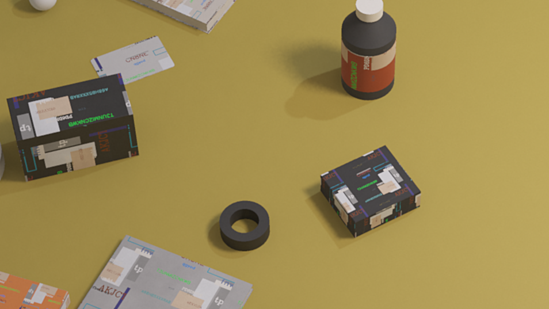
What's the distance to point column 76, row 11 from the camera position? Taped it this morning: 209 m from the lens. 209 m can't be right. It looks like about 209cm.
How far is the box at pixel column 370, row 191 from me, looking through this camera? 187cm, roughly.
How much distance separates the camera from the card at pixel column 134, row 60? Approximately 204cm.
